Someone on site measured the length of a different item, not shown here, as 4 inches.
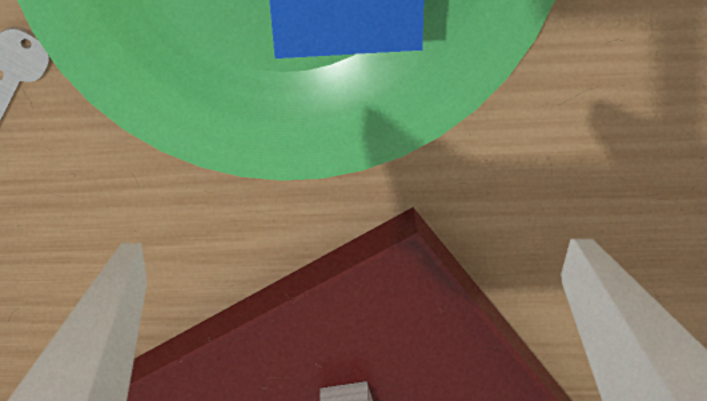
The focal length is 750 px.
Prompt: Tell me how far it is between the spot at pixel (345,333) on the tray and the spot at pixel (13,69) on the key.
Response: Approx. 7.5 inches

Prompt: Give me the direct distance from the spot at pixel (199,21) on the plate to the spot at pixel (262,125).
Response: Approx. 1.8 inches

